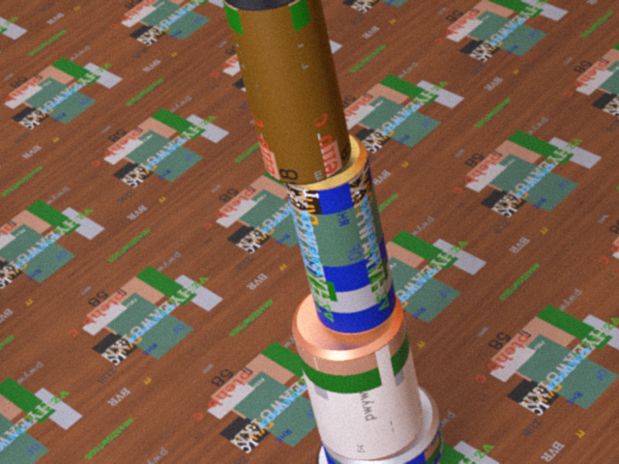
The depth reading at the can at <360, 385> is 105.8 cm.
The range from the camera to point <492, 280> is 132 cm.
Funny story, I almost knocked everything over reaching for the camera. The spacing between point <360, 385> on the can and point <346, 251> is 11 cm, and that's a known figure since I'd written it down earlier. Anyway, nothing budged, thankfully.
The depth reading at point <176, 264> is 143.5 cm.
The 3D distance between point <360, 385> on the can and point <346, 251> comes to 11 cm.
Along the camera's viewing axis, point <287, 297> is 138 cm out.
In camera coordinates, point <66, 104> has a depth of 164.1 cm.
